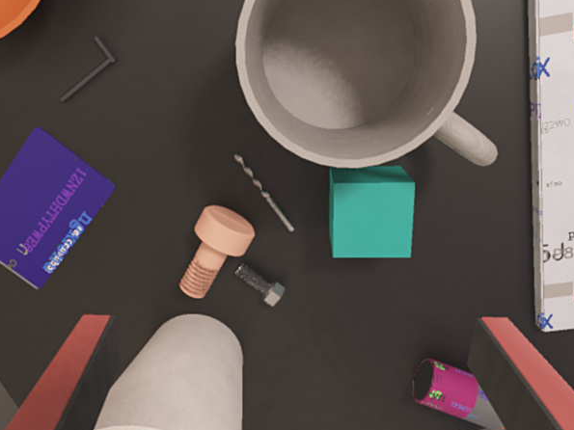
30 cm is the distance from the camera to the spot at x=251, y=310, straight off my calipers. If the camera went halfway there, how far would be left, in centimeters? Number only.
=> 15
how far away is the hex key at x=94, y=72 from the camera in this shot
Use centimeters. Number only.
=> 25.7
